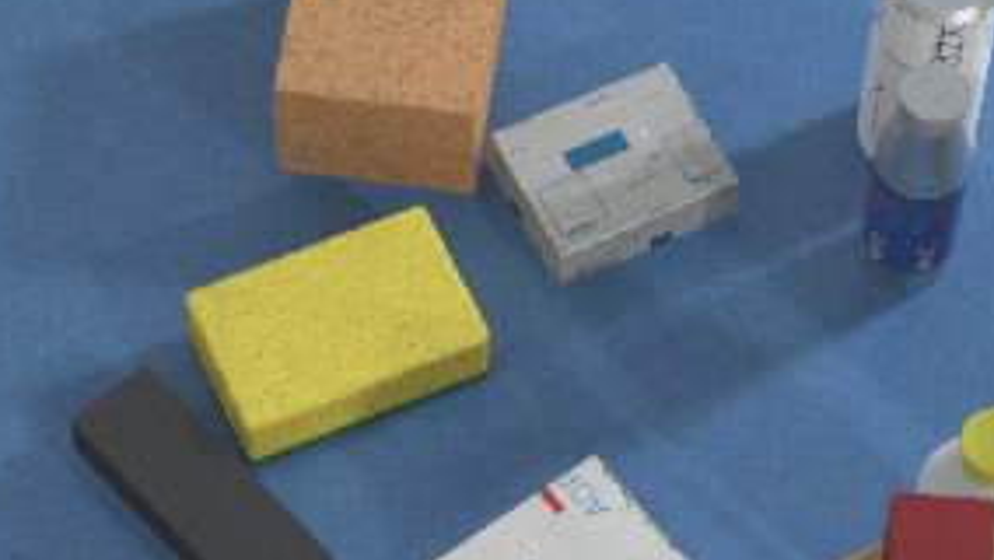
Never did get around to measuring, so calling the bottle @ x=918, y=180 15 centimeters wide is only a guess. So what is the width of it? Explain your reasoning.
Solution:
Distance from the camera: about 185.0 cm
Edge pixels: (871, 167), (964, 185)
Span in pixels = sqrt((964 - 871)^2 + (185 - 167)^2) = 95 px
Focal length: about 4300 px
Physical span = distance from the camera * span in pixels / focal length = 185.0 * 95 / 4300 = 4.1 cm
